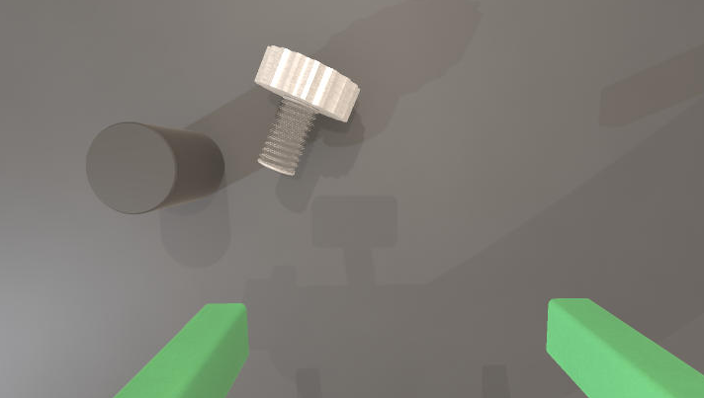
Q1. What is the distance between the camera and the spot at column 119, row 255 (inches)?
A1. 8.4

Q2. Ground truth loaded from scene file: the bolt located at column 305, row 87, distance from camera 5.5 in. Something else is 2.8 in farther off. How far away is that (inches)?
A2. 8.3

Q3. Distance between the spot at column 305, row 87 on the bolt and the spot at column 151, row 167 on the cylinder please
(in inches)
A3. 2.8

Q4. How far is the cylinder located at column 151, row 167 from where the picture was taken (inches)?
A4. 5.7

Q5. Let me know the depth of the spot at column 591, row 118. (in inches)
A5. 7

